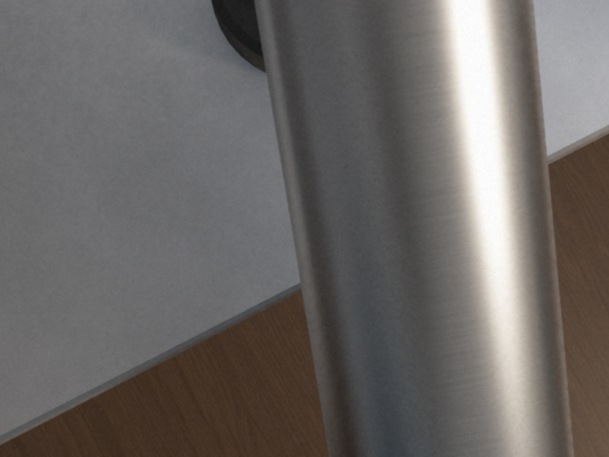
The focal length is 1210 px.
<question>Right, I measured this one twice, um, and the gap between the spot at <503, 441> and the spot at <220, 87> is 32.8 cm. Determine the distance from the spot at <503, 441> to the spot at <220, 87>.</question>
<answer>32.8 cm.</answer>
